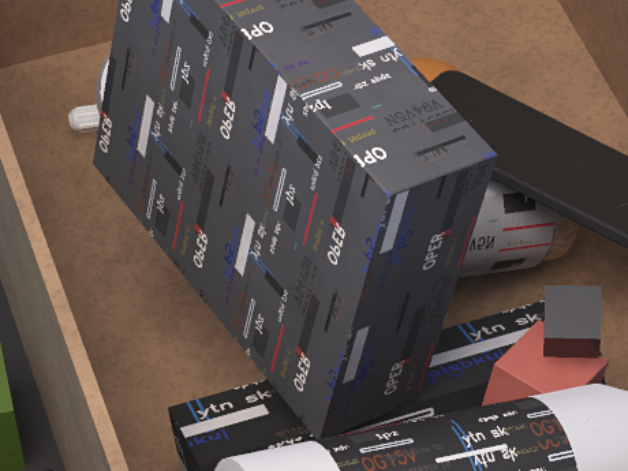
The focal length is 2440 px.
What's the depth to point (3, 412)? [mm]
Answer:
1293 millimeters
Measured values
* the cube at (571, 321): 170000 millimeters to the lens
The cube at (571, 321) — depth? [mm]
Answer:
It looks closer to 1184 millimeters, so I'd double-check that 170000 millimeters.
